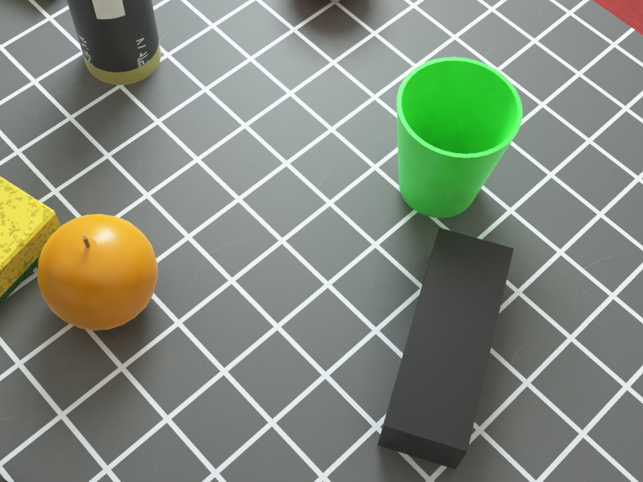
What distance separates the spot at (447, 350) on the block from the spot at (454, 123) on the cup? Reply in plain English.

I get 175 mm.

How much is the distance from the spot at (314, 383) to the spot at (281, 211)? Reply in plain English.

About 131 mm apart.

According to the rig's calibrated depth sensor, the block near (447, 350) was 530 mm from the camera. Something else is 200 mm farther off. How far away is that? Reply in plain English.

Going by the figure you gave, it's 730 mm.

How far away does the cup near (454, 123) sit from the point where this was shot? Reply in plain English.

It's 619 mm away.

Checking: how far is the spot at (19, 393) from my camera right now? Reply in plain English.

That's 548 mm.

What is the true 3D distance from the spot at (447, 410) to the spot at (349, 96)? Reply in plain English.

271 mm

